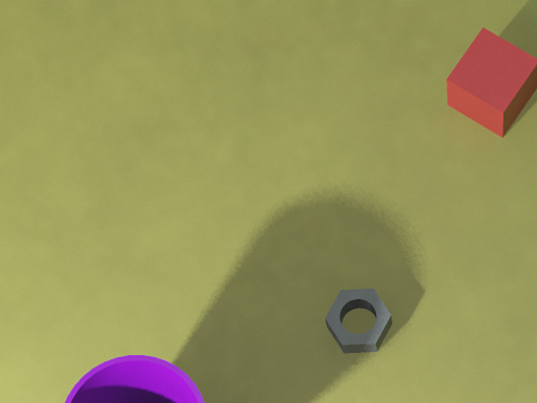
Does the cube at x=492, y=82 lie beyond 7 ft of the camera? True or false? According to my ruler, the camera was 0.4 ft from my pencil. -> False
